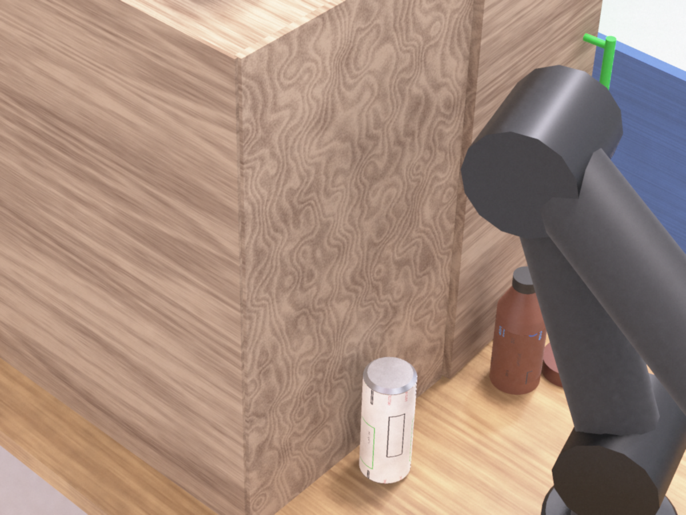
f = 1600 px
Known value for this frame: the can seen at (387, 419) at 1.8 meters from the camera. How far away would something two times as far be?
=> That comes to 3.6 meters.
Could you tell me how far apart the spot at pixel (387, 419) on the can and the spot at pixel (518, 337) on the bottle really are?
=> It comes to 0.2 meters.
